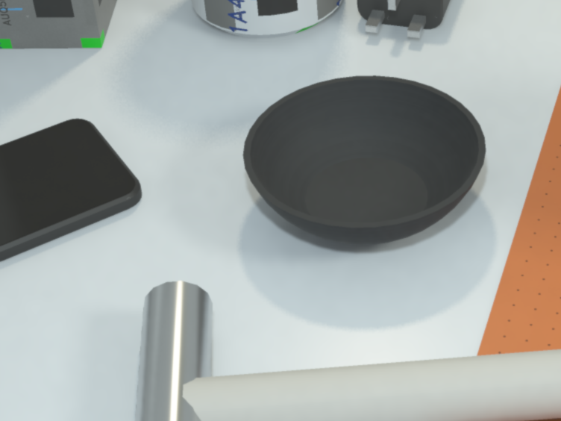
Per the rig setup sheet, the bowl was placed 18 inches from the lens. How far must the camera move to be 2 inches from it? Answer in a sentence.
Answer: That would be 16 inches.
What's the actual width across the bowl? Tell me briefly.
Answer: 3 inches wide.
